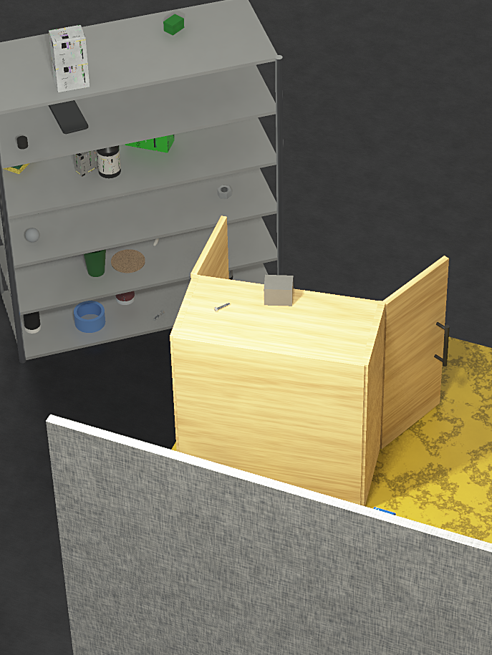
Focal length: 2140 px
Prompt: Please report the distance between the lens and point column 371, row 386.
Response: 4.68 metres

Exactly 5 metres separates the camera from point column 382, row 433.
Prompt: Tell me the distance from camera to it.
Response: 5 metres

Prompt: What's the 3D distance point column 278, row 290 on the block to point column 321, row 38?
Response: 3.16 metres

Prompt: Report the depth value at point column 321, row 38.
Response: 7.69 metres

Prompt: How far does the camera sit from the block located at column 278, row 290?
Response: 4.69 metres

